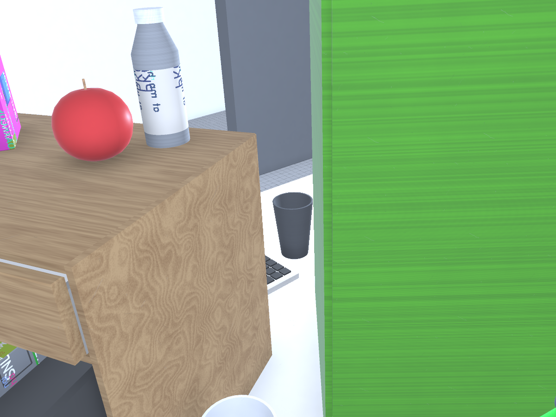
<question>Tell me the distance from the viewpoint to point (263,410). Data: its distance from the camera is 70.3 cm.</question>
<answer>70.3 cm</answer>
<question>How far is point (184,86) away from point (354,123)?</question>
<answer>539.5 cm</answer>
